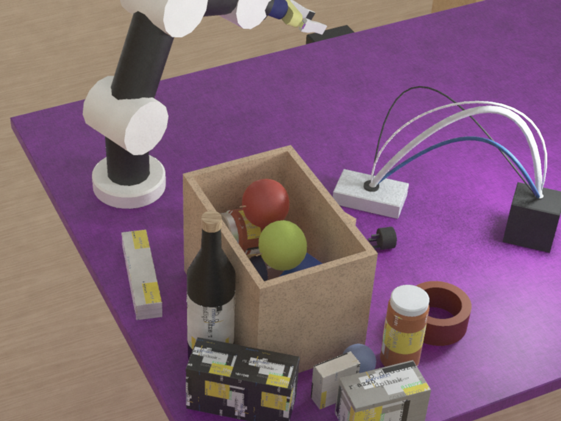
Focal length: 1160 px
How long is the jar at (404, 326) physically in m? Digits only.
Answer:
0.13
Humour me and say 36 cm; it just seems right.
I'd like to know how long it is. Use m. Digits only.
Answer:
0.13
